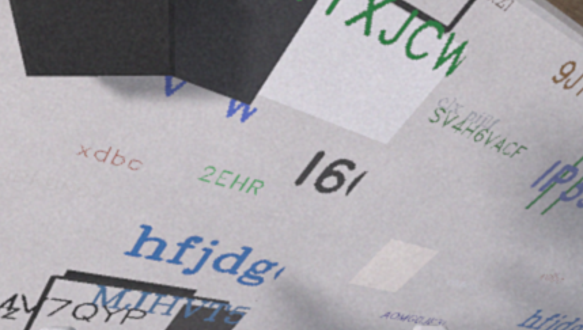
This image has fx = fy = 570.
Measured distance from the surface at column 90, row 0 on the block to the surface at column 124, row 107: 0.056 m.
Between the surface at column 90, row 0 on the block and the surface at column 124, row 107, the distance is 0.056 m.
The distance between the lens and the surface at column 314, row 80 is 0.208 m.
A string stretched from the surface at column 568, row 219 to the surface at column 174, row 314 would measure 0.219 m.
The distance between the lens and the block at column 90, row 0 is 0.147 m.
